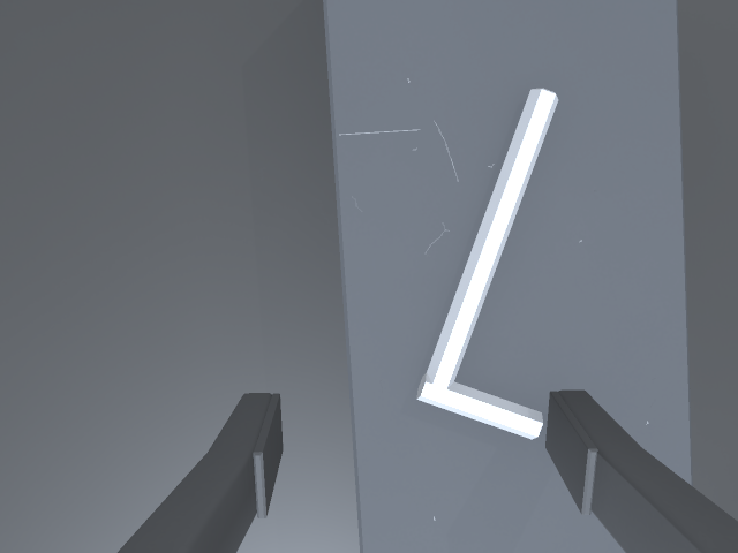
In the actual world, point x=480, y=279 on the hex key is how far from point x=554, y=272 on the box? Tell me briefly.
Estimated: 0.018 m.
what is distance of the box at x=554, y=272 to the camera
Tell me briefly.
It's about 0.128 m away.
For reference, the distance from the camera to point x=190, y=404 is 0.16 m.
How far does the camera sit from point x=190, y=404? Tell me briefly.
The stated value is 0.16 m.
